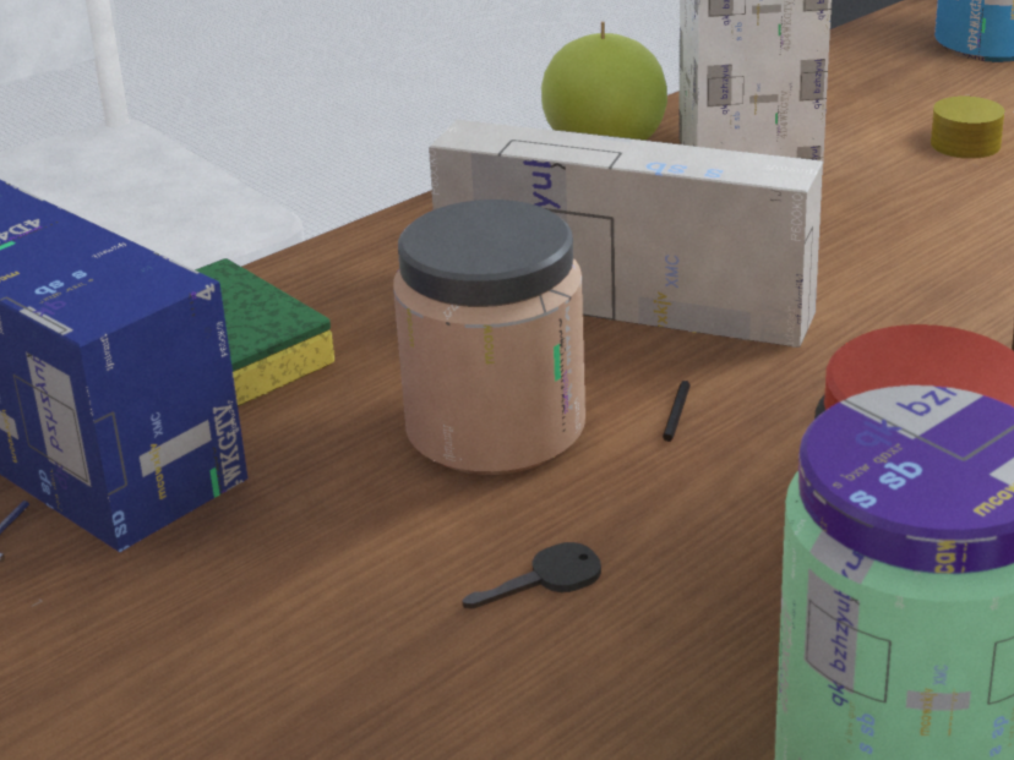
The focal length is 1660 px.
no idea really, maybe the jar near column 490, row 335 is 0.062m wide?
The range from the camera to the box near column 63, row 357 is 0.629m.
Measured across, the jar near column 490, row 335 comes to 0.076m.
